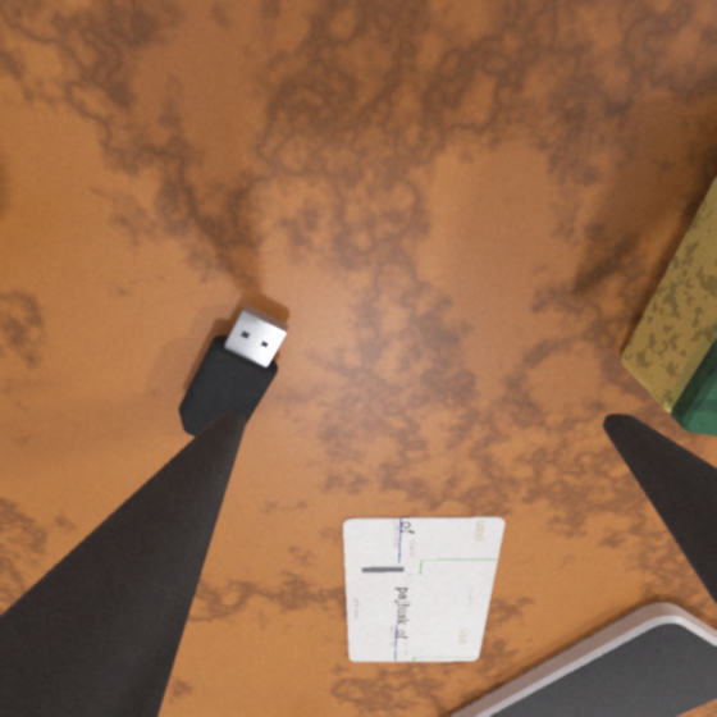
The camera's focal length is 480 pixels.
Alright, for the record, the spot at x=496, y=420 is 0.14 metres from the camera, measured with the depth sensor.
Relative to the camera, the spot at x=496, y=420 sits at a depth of 0.14 metres.
